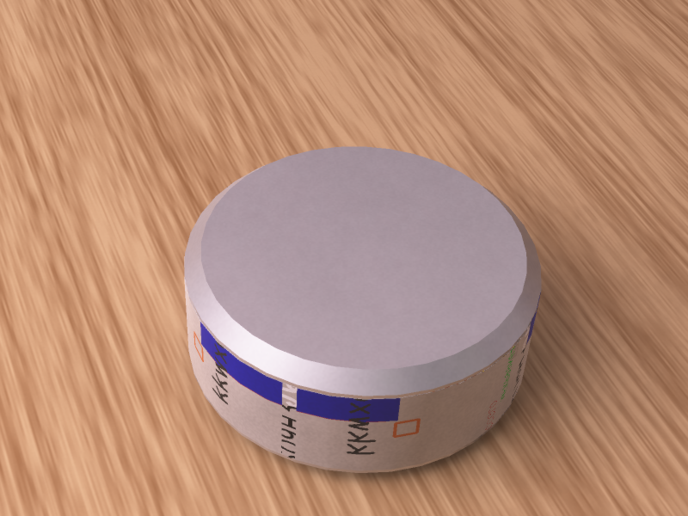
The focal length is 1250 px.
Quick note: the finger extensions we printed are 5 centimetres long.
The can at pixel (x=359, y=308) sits 28 centimetres from the camera.
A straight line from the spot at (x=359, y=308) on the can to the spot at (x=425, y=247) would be 3 centimetres long.
